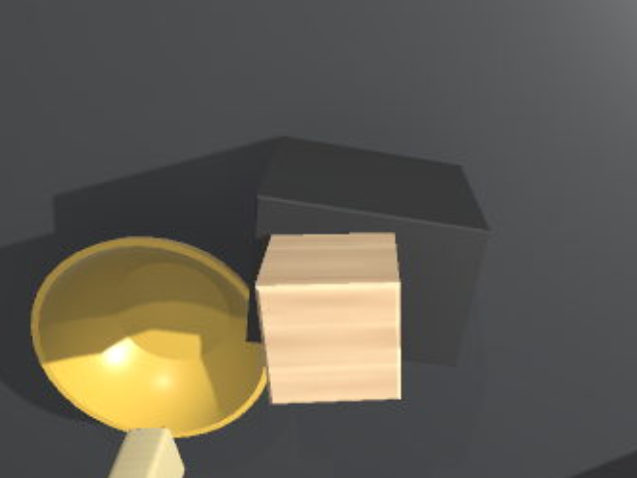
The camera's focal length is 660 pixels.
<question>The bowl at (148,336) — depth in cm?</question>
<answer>34.5 cm</answer>
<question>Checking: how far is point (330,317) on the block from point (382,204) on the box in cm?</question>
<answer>5.8 cm</answer>
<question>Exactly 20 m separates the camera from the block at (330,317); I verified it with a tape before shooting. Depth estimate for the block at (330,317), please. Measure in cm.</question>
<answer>It looks closer to 19.7 cm, so I'd double-check that 20 m.</answer>
